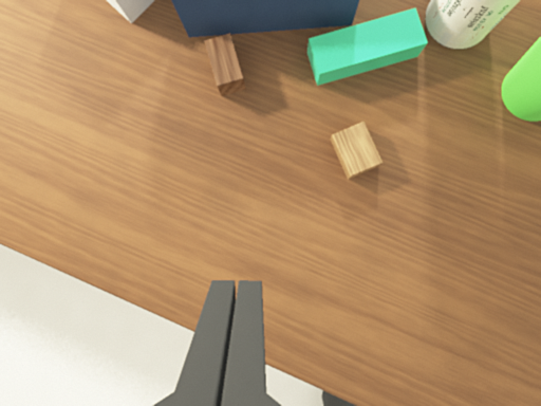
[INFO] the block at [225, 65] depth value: 0.383 m.
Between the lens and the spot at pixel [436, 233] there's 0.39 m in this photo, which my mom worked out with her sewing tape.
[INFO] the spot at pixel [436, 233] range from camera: 0.39 m.
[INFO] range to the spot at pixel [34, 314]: 1.081 m.
